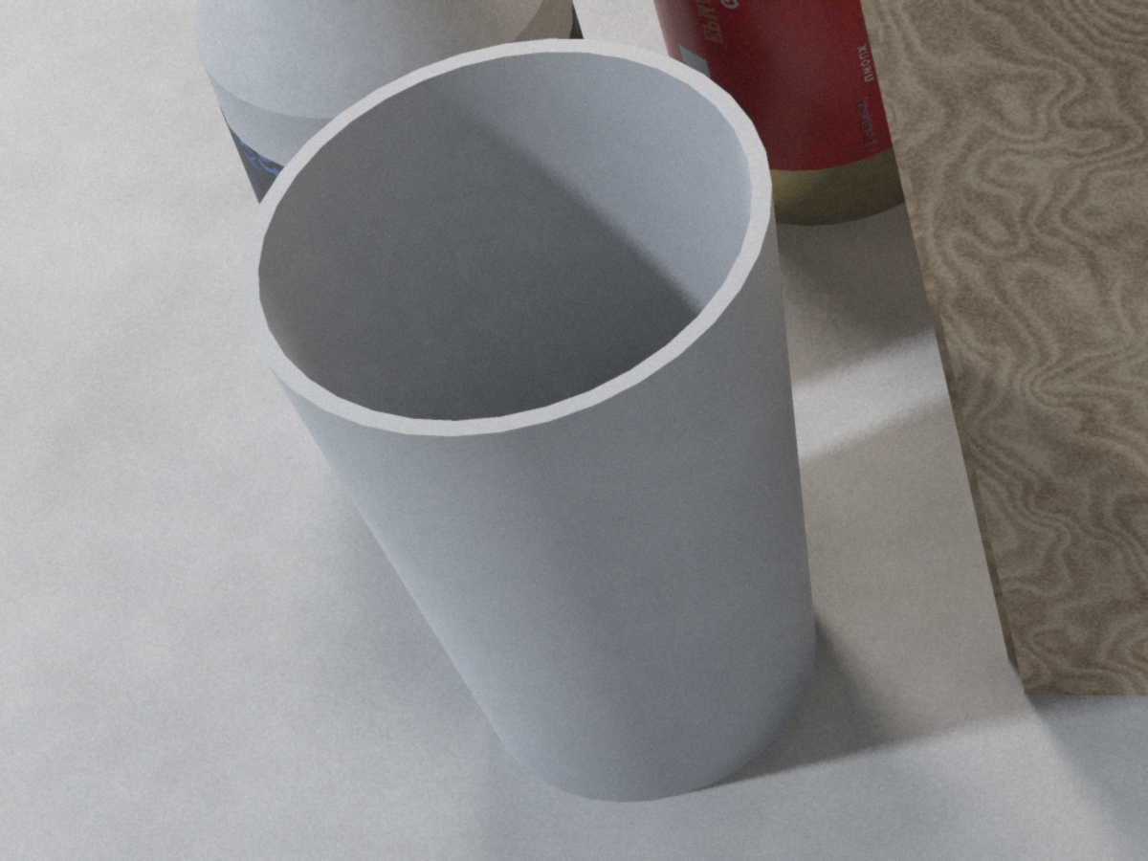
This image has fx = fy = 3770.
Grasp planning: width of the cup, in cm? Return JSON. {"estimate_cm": 7.6}
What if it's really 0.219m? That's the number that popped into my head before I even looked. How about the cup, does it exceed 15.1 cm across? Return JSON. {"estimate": false}
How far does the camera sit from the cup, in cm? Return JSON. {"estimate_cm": 63.7}
